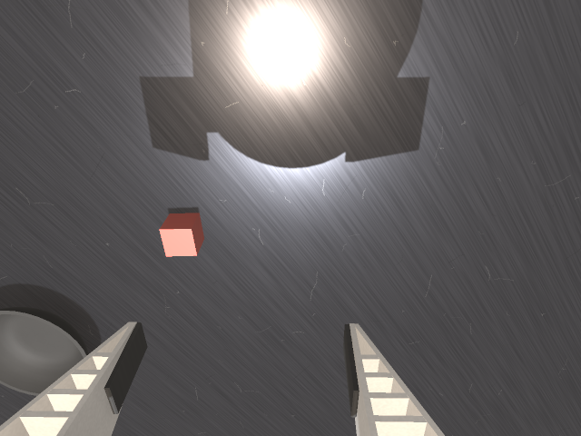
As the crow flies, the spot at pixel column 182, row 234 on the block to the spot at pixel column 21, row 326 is 16 centimetres.
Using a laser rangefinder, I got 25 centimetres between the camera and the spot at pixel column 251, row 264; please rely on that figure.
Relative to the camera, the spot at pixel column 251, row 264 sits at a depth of 25 centimetres.
